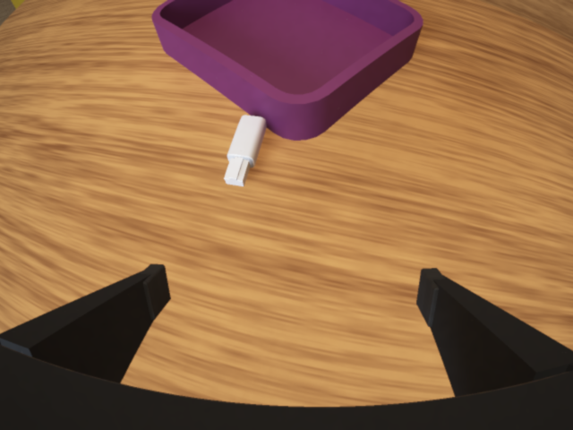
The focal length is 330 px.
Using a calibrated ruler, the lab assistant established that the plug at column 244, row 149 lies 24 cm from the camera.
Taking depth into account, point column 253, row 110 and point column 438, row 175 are 16 cm apart.
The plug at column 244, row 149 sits 24 cm from the camera.
